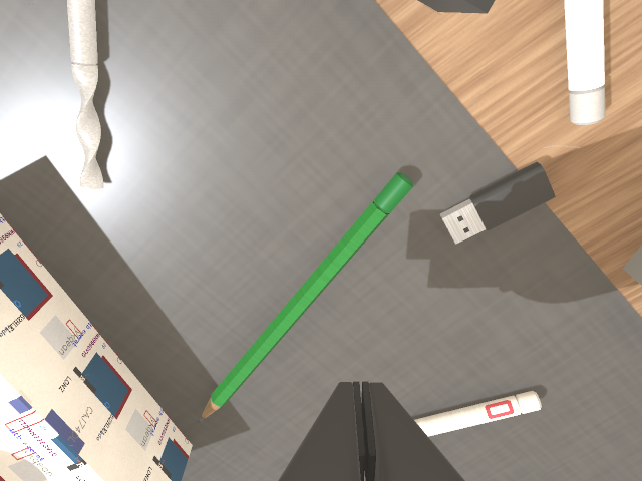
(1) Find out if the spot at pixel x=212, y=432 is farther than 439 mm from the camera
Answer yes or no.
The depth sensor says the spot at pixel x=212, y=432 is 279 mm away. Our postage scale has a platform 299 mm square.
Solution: No
